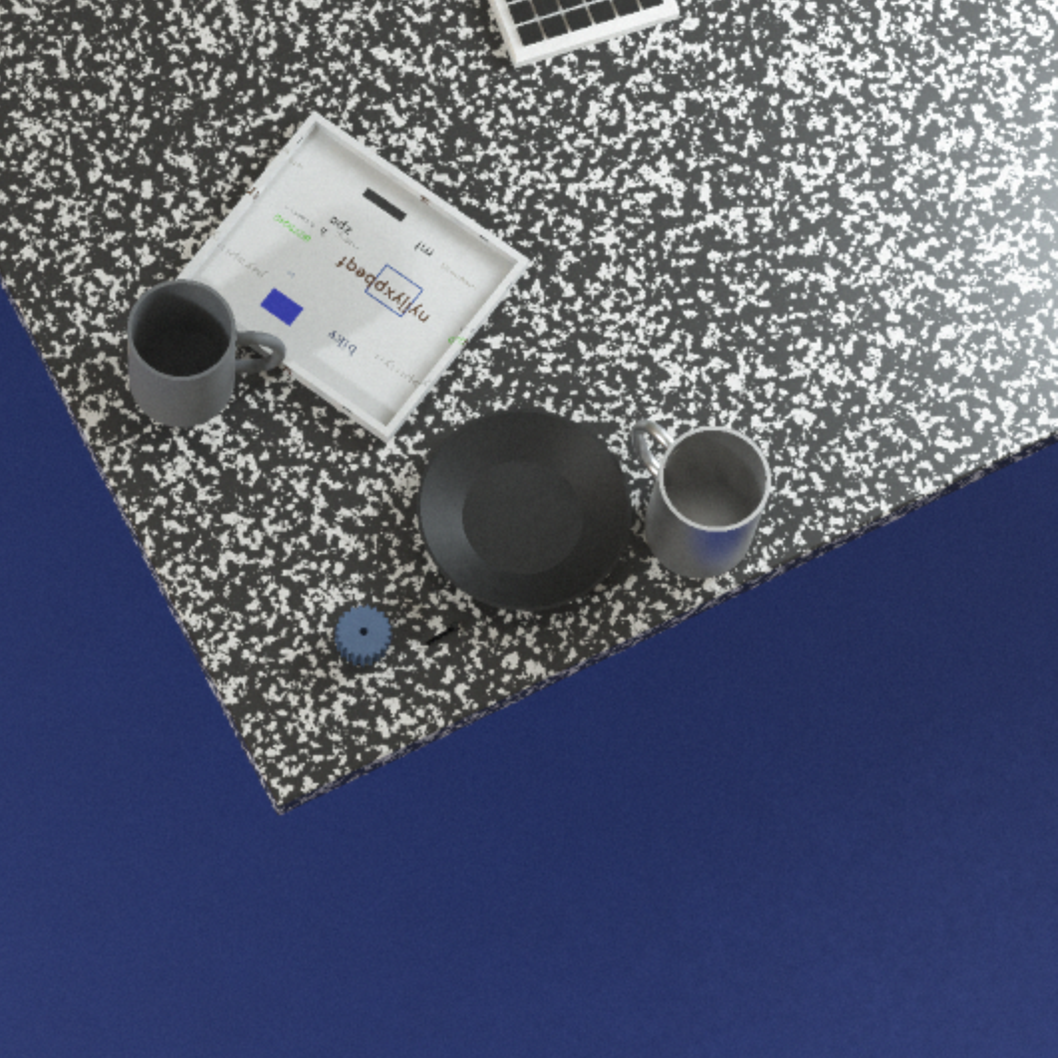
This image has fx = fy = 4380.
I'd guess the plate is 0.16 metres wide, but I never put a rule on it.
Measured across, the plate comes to 0.15 metres.
